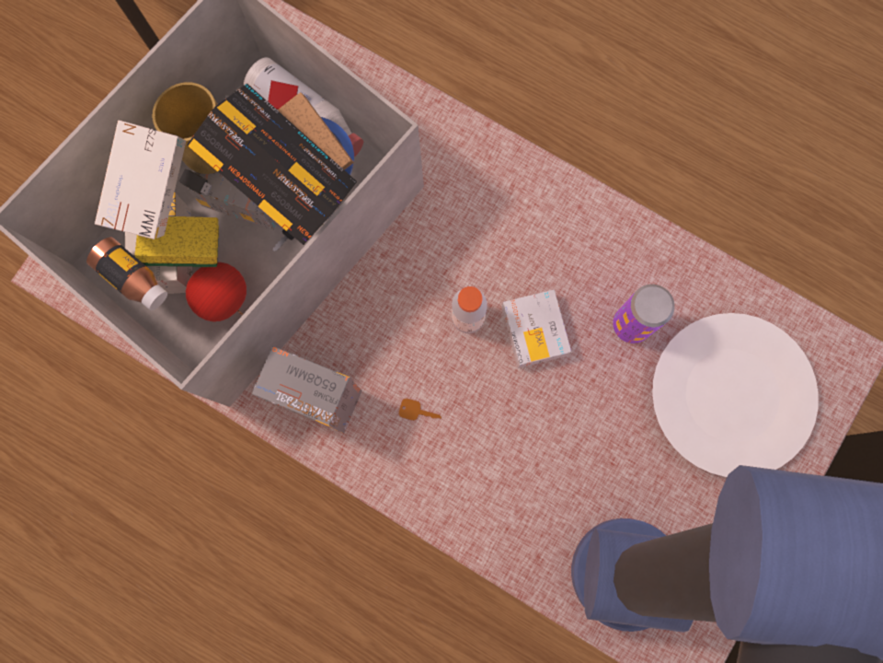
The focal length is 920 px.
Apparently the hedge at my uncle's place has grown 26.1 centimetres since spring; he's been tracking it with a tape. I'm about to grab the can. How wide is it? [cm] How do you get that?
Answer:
Depth ≈ 110.1 cm
Endpoints: (629, 299), (658, 328)
Apparent size = sqrt((658 - 629)^2 + (328 - 299)^2) = 41 px
Actual size = depth * apparent size / focal length = 110.1 * 41 / 920 = 4.9 cm
